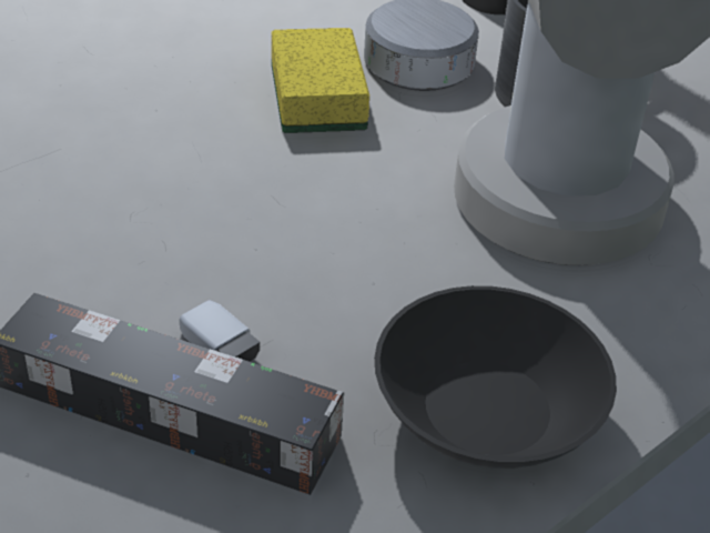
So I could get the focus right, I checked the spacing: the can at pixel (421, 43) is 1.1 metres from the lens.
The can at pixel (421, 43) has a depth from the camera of 1.1 metres.
